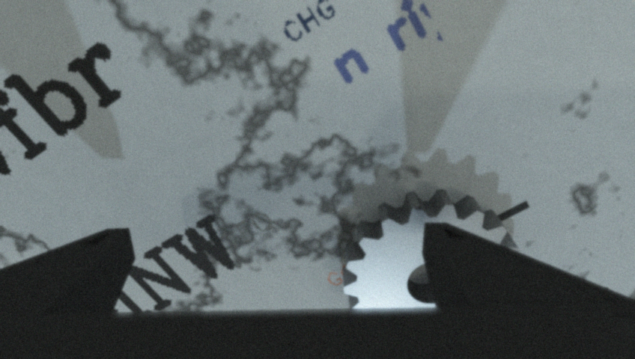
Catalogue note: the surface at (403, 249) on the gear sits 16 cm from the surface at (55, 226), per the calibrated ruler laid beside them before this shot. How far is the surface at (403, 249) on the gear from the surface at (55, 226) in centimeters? 16 cm
